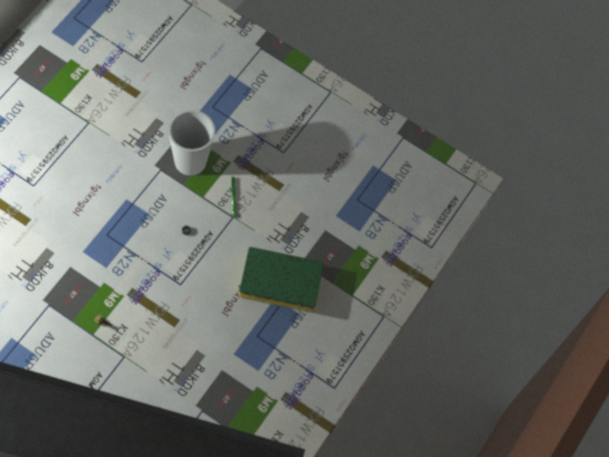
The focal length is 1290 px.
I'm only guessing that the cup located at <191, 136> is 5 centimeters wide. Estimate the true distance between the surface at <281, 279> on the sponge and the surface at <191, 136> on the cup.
about 26 centimeters
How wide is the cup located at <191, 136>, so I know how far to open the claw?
about 6 centimeters
